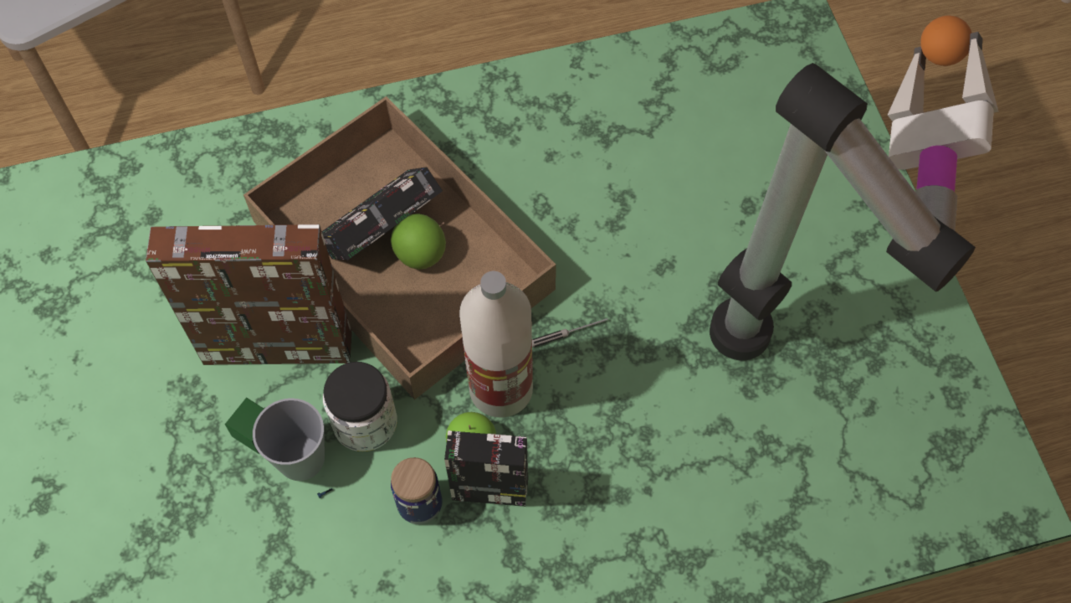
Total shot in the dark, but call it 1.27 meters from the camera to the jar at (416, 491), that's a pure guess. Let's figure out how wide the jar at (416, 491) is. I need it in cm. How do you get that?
Depth ~ 165.1 cm
Opposite edges: (393, 496), (438, 485)
Apparent span = sqrt((438 - 393)**2 + (496 - 485)**2) = 46 px
Focal length ~ 1320 px
Physical span = depth * apparent span / focal length = 165.1 * 46 / 1320 = 5.8 cm
